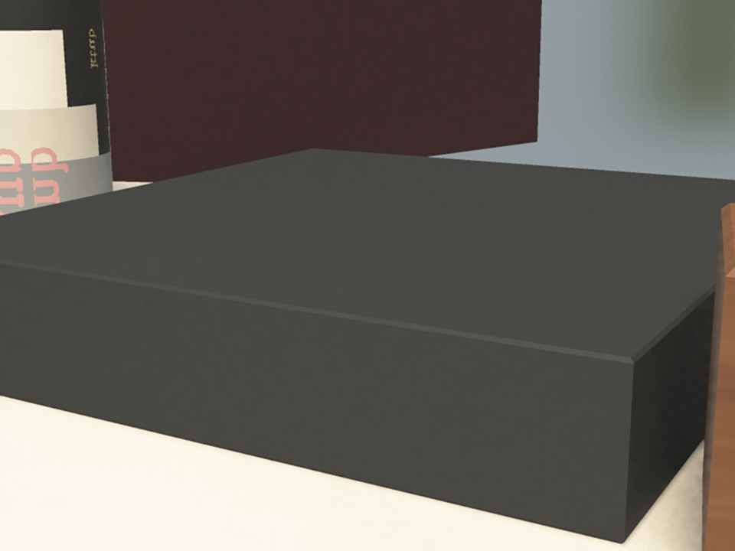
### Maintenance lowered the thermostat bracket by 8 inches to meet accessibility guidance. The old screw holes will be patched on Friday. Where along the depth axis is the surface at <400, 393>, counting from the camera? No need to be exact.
About 9 inches.

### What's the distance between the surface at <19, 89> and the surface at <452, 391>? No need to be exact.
About 11 inches.

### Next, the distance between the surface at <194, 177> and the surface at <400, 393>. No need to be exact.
About 8 inches.

